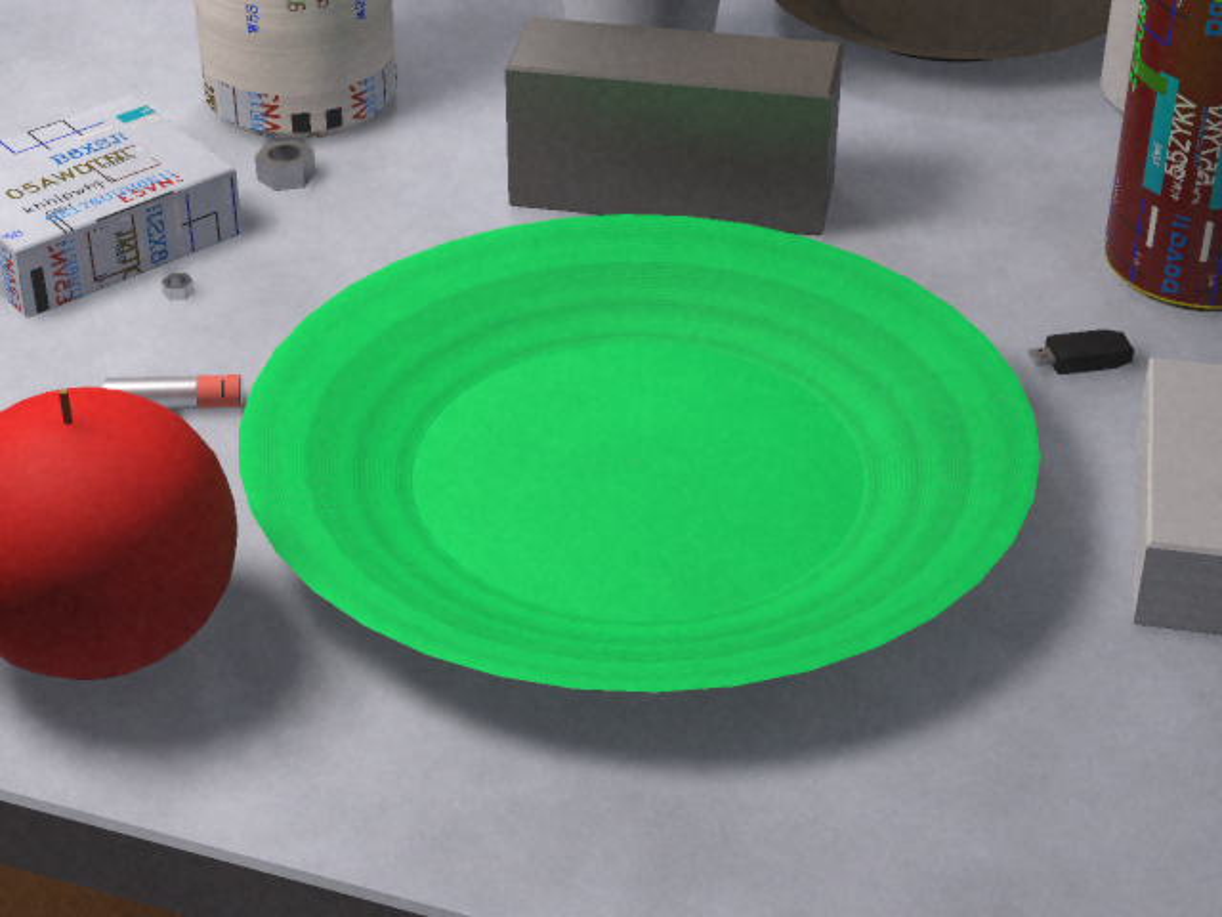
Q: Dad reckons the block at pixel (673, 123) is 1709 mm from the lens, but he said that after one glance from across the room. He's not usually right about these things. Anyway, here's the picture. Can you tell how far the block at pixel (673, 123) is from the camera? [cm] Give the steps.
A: Physical span ≈ 11.8 cm
Endpoints: (506, 111), (836, 139)
Apparent span = √((836 - 506)² + (139 - 111)²) = 331 px
Focal length ≈ 2370 px
Depth = focal length · physical span / apparent span = 2370 · 11.8 / 331 = 84.5 cm
